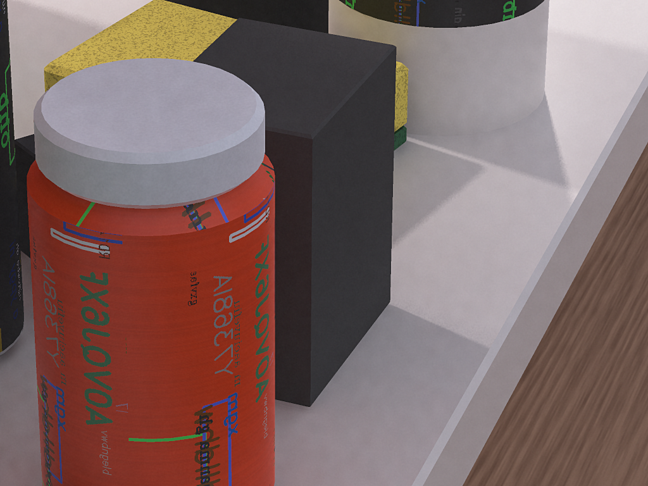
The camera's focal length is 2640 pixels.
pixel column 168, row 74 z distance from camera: 26 inches
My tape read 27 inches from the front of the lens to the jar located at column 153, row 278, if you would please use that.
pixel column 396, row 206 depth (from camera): 36.1 inches
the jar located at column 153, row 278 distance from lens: 27 inches
